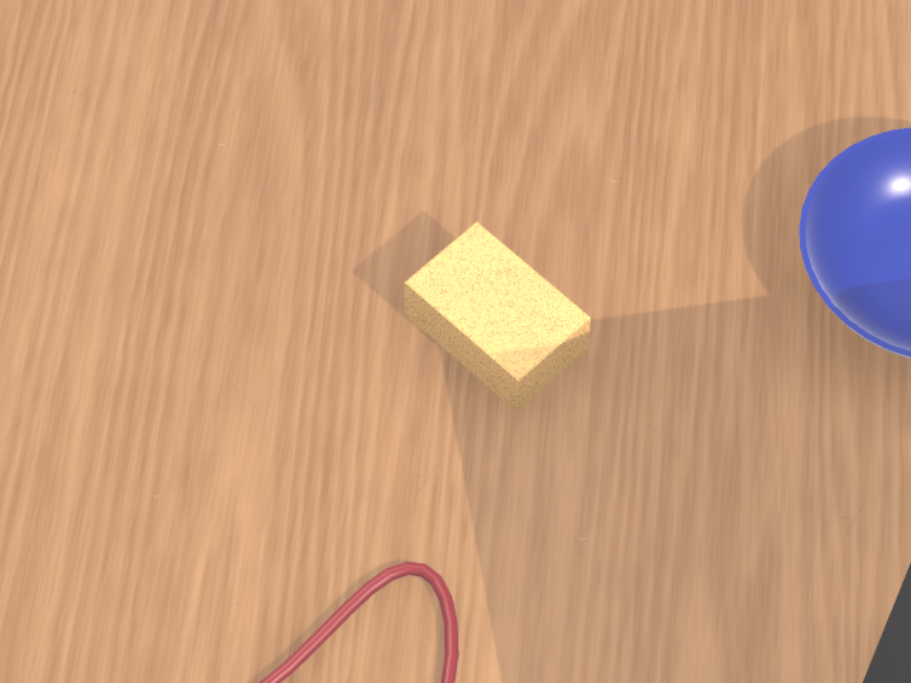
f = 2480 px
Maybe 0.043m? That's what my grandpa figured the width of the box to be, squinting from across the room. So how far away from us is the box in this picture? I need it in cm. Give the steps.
Physical size ~ 5.4 cm
Endpoints: (457, 359), (534, 270)
Size in pixels = sqrt((534 - 457)**2 + (359 - 270)**2) = 118 px
Depth = focal length * physical size / size in pixels = 2480 * 5.4 / 118 = 113.5 cm
